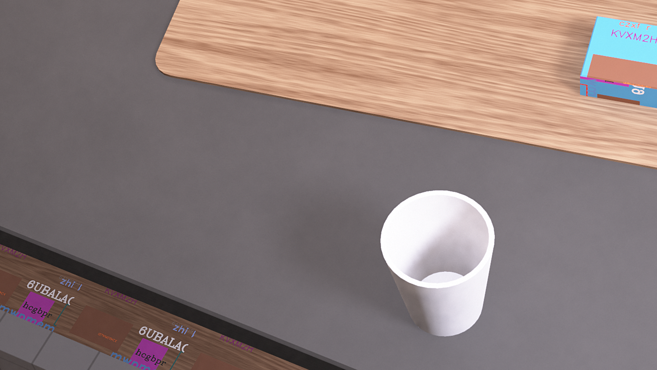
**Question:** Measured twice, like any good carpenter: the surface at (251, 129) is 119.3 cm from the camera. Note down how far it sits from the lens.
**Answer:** Depth: 119.3 cm.

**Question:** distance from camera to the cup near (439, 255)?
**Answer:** 109.8 cm.

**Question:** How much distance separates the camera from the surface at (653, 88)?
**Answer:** It's 114.4 cm away.

